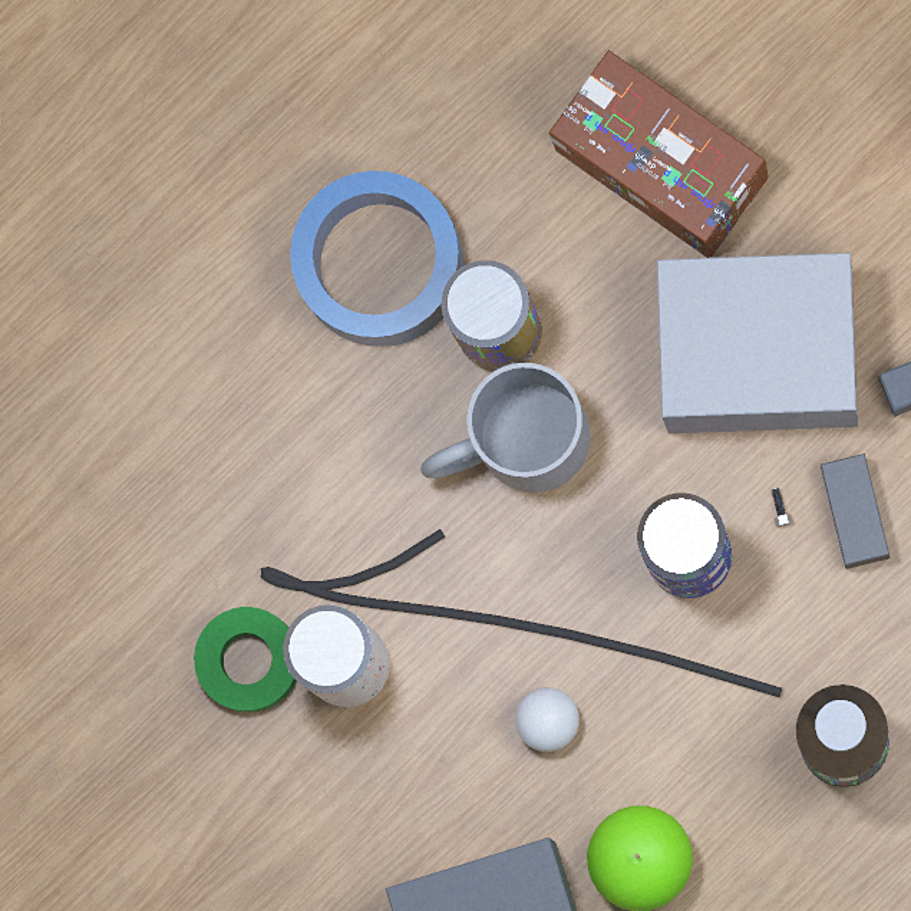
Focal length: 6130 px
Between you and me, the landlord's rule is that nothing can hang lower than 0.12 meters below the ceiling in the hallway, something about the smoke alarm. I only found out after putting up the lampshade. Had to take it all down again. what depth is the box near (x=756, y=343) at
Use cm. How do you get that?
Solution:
Physical size ≈ 11.8 cm
Endpoints: (660, 346), (854, 339)
Size in the image = √((854 − 660)² + (346 − 339)²) = 194 px
Depth = focal length × physical size ÷ size in the image = 6130 × 11.8 ÷ 194 = 372.9 cm
